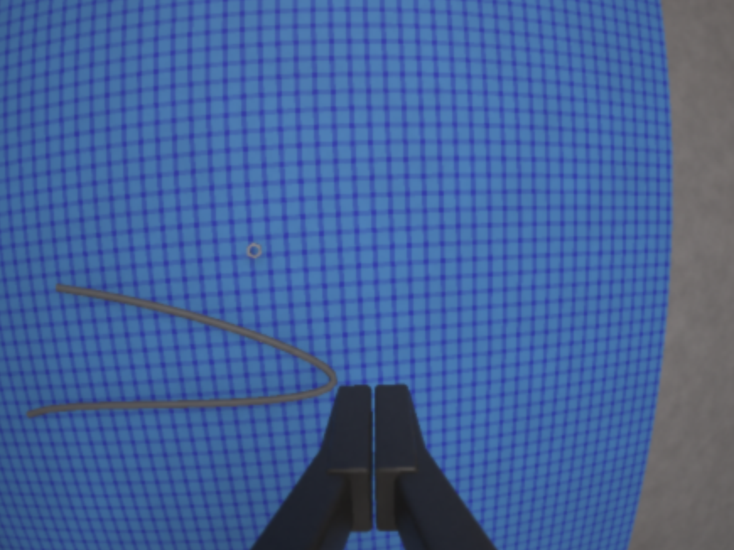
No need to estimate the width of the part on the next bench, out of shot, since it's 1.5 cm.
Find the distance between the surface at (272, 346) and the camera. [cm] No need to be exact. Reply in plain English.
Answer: Measured from the camera, the surface at (272, 346) is 37 cm away.
